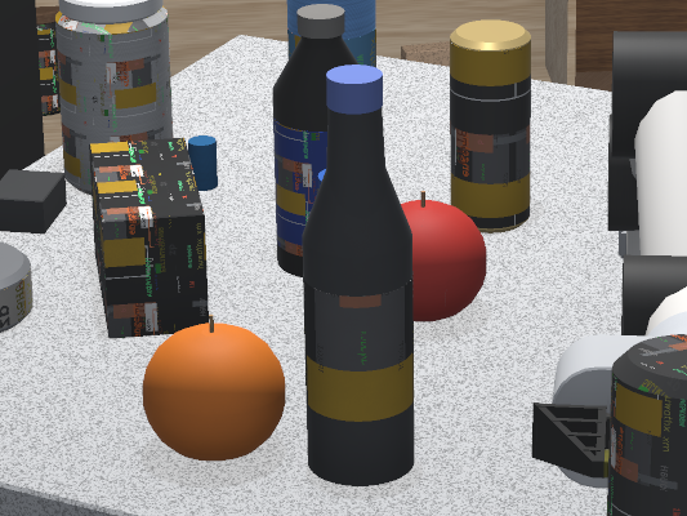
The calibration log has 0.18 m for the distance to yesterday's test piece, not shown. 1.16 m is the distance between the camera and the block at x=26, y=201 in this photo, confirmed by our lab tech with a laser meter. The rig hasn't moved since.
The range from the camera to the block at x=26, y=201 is 1.16 m.
